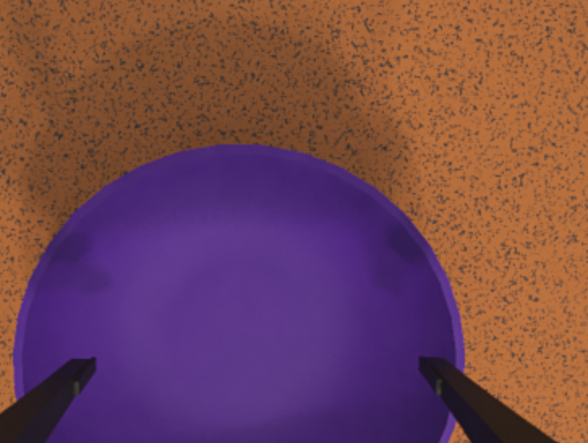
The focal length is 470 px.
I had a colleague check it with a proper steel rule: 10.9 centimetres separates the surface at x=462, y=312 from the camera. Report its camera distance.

10.9 centimetres.

